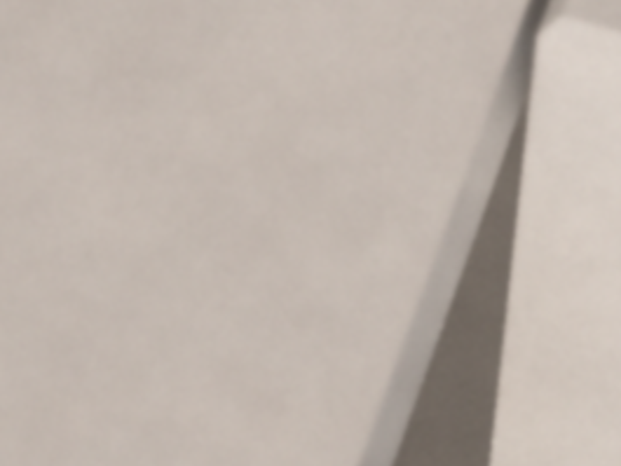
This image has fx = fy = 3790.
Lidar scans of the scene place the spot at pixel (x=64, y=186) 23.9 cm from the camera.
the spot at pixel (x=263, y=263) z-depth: 23.6 cm
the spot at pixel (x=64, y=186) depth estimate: 23.9 cm
